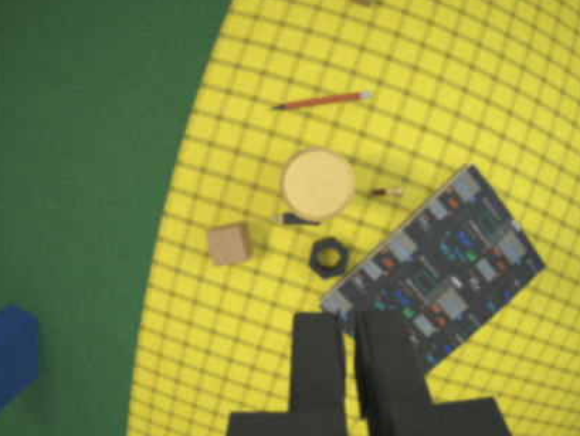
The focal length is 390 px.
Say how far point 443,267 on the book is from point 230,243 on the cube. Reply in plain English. Roughly 8.6 inches.
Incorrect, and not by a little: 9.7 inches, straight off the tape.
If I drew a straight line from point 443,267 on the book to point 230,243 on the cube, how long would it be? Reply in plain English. 9.7 inches
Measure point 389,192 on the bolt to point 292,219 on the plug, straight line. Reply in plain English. It comes to 4.5 inches.
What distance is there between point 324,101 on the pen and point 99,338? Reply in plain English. It comes to 59.9 inches.
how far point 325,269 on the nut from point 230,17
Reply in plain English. It comes to 12.9 inches.
